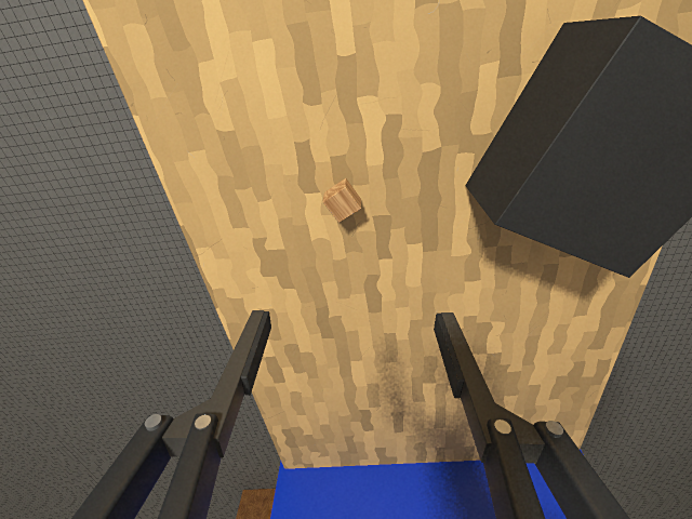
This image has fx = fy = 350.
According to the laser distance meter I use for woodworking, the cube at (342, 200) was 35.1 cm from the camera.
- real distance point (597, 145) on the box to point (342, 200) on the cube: 21.3 cm.
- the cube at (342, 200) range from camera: 35.1 cm.
